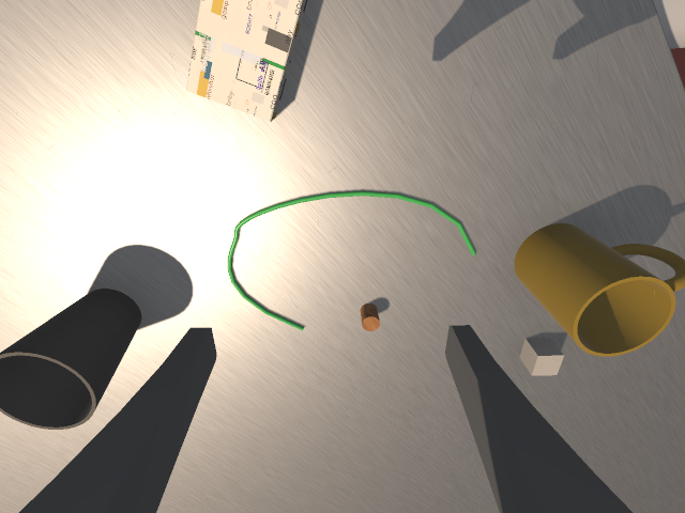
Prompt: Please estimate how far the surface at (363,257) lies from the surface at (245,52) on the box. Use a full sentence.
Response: The distance from the surface at (245,52) on the box to the surface at (363,257) is 7.7 inches.

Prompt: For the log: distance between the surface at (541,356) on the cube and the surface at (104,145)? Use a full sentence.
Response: A straight line from the surface at (541,356) on the cube to the surface at (104,145) would be 17.9 inches long.

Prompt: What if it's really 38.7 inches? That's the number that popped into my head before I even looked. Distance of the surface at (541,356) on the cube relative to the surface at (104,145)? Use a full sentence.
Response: The distance from the surface at (541,356) on the cube to the surface at (104,145) is 17.9 inches.

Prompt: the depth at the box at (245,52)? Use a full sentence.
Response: The camera sees the box at (245,52) at a depth of 9.6 inches.

